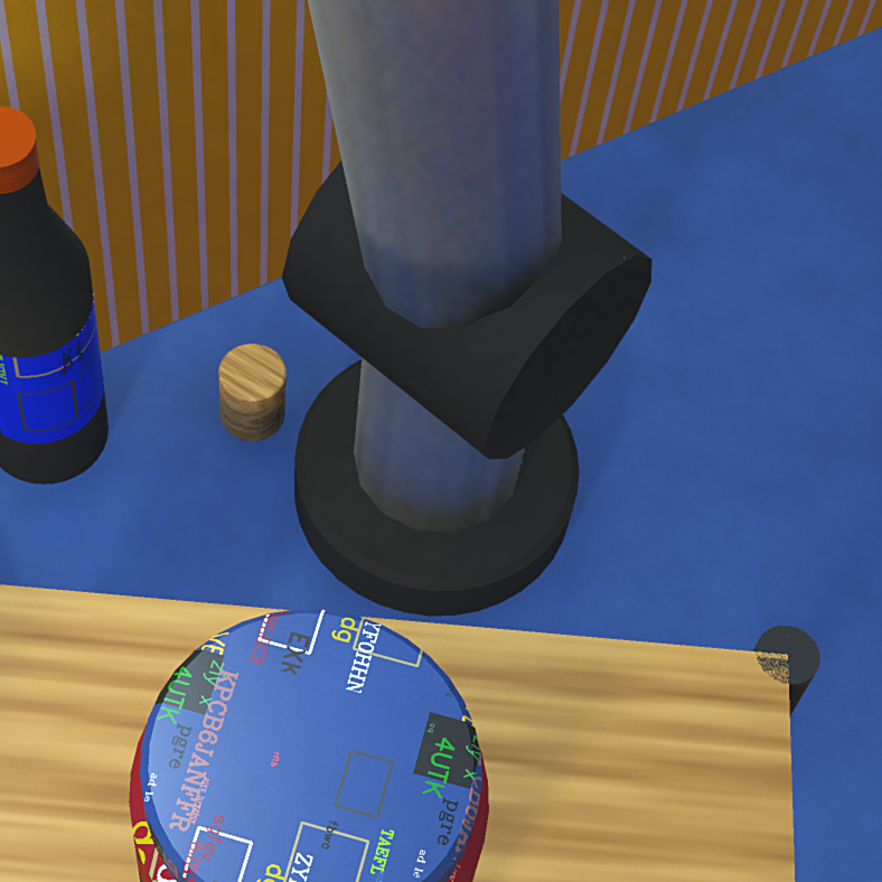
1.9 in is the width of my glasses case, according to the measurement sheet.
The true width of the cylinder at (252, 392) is 1.2 in.
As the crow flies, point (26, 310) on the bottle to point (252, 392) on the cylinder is 5.7 in.
